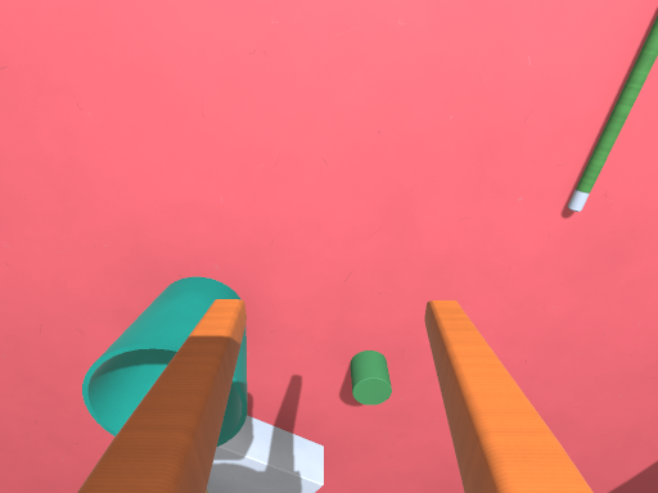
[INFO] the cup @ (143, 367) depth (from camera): 26.8 cm
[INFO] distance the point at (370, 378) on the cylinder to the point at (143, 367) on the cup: 15.3 cm
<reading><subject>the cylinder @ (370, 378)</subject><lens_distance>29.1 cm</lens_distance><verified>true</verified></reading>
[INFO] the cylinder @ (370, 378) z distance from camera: 29.1 cm
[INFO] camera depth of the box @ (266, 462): 32.6 cm
